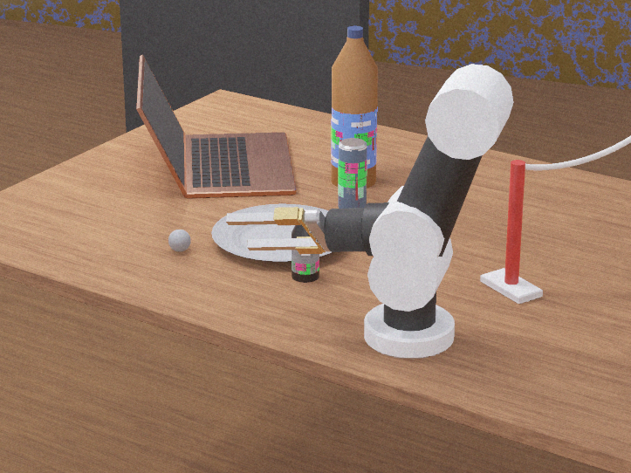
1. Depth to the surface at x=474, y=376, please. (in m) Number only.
2.47
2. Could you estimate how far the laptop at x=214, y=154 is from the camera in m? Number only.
3.28
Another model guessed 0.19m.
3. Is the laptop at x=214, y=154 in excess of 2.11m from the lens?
yep
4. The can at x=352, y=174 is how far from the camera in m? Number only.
3
